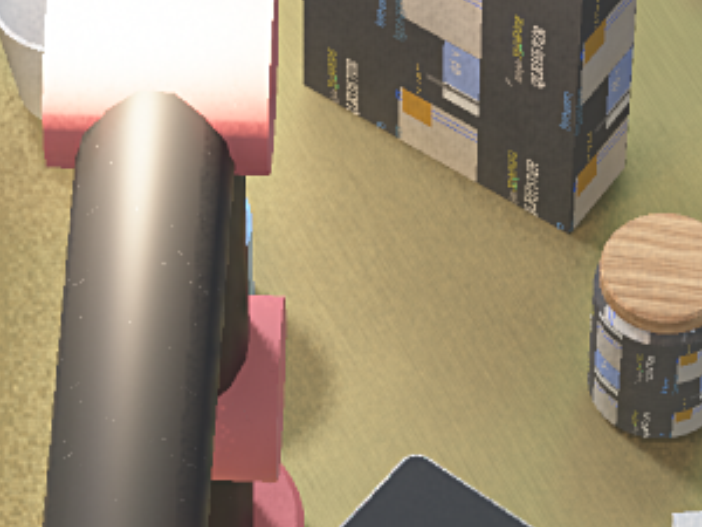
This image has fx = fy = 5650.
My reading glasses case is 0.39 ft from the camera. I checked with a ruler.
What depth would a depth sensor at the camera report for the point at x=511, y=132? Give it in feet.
10
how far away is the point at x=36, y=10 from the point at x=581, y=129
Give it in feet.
1
